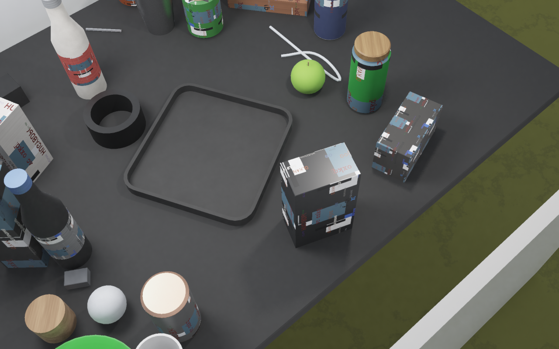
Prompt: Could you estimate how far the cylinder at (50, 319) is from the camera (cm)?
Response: 83.6 cm from the camera.

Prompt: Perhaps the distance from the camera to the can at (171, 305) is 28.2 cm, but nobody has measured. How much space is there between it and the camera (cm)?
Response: Roughly 76.9 cm.

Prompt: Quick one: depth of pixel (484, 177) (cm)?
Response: I'd estimate 177.7 cm.

